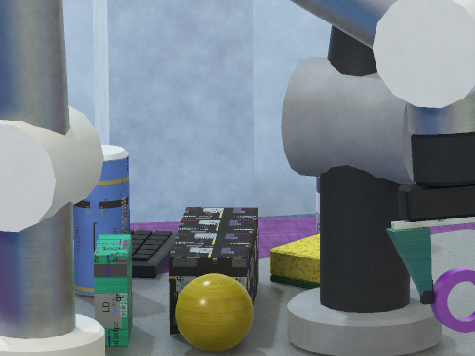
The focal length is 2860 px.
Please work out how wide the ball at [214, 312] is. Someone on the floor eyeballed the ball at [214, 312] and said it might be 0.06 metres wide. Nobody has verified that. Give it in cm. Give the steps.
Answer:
Distance from the camera ≈ 242.0 cm
Edge pixels: (186, 339), (241, 285)
Apparent span = √((241 - 186)² + (339 - 285)²) = 77 px
Physical span = distance from the camera · apparent span / focal length = 242.0 · 77 / 2860 = 6.5 cm
